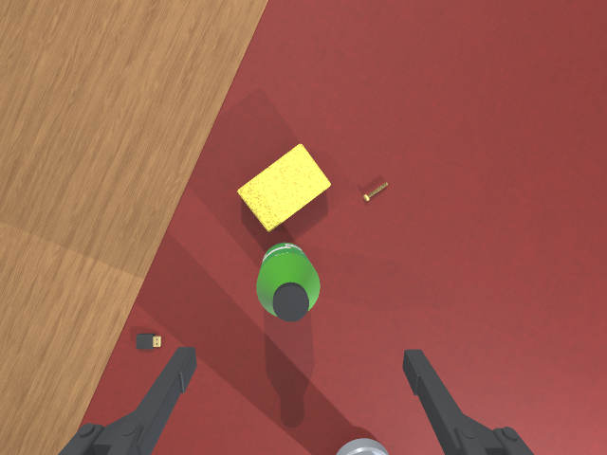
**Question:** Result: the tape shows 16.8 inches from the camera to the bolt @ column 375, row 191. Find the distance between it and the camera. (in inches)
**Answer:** That's 16.8 inches.

